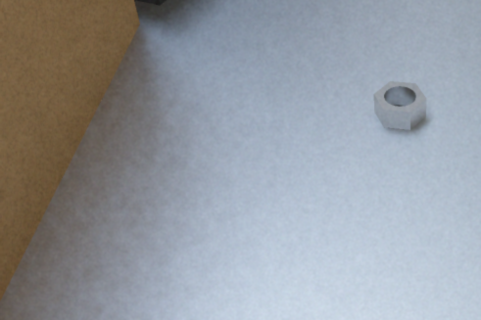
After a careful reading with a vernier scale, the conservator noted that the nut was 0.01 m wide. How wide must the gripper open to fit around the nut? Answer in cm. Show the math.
Real size = 1.0 cm (as stated)
There's nothing to calculate: the width is 1.0 cm.
